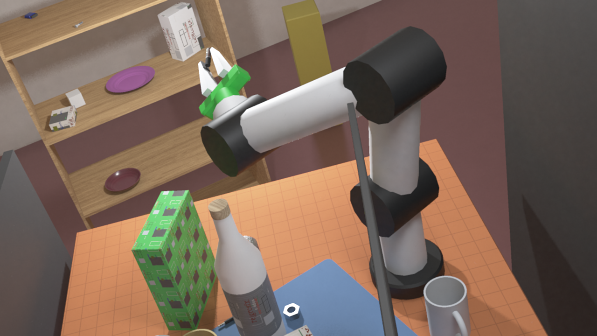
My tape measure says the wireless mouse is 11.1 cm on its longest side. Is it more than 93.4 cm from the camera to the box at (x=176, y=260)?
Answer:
Yes.
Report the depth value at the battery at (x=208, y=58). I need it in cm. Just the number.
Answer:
145.7
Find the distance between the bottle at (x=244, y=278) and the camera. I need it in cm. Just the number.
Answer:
112.8
